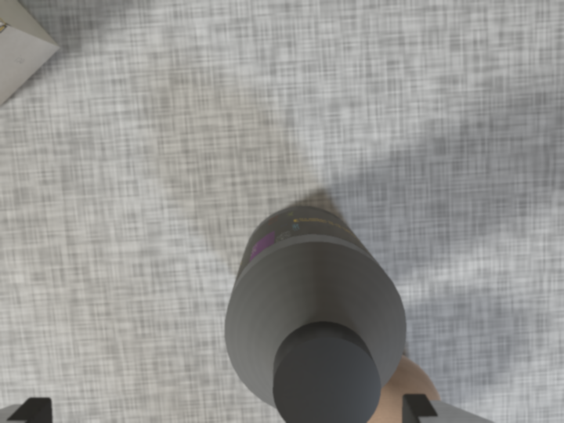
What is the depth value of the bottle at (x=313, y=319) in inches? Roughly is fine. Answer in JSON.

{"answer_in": 6}

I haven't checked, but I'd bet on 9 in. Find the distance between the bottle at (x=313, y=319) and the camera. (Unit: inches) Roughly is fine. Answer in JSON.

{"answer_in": 6}

